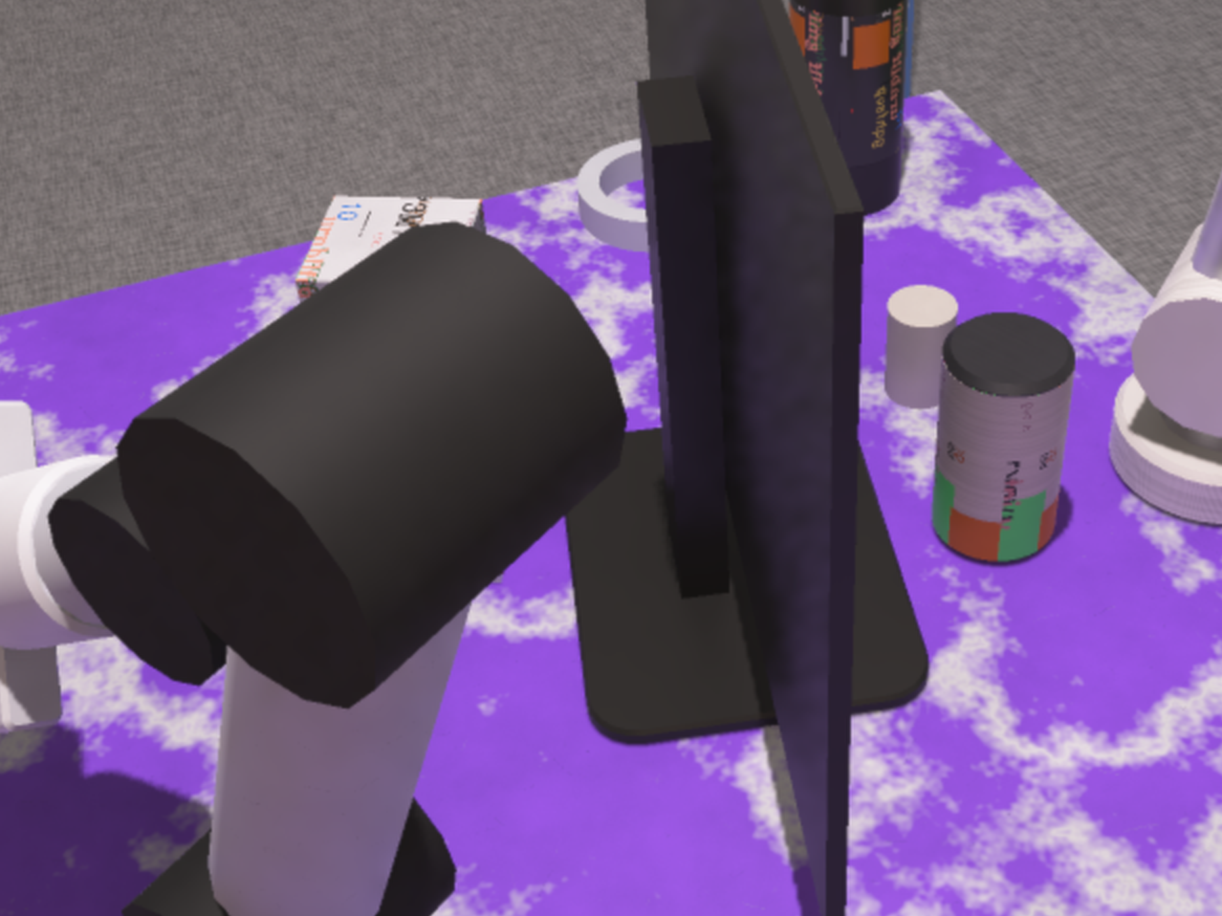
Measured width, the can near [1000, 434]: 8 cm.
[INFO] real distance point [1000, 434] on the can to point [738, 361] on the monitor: 24 cm
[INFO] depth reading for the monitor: 92 cm
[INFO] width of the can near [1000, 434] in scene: 8 cm
